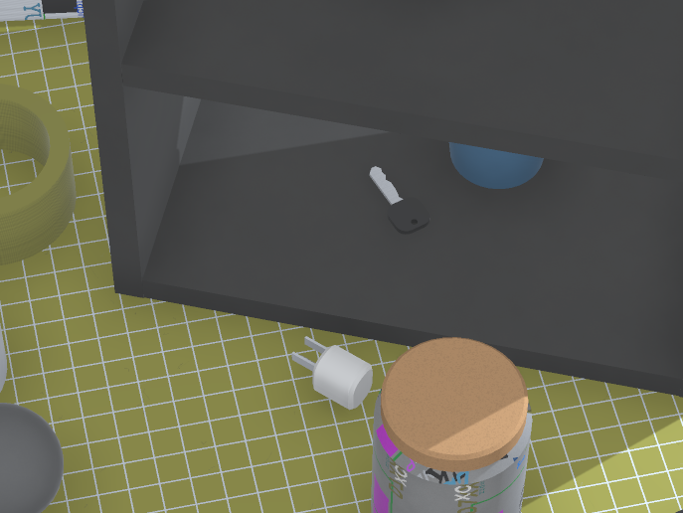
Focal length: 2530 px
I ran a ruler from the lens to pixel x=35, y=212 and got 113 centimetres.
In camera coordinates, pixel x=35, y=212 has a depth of 113 centimetres.
